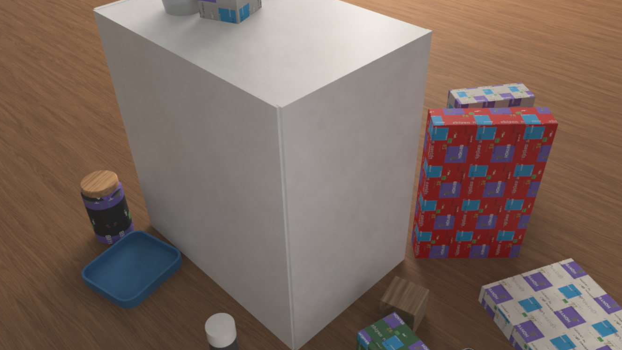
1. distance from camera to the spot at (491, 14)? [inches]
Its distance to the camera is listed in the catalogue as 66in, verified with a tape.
66
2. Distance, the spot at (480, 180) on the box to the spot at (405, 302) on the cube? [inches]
8.1
